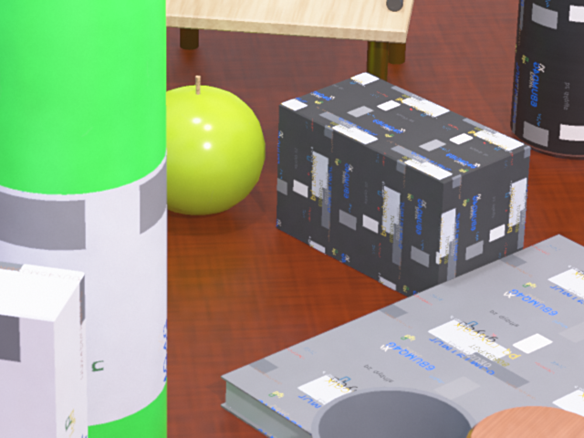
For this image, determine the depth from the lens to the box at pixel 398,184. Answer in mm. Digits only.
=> 1275
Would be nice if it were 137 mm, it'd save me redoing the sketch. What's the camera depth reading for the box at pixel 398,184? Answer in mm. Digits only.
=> 1275
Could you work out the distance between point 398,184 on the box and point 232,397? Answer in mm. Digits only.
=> 155
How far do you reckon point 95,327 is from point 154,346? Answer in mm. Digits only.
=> 40
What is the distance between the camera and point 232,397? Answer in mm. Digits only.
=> 1192
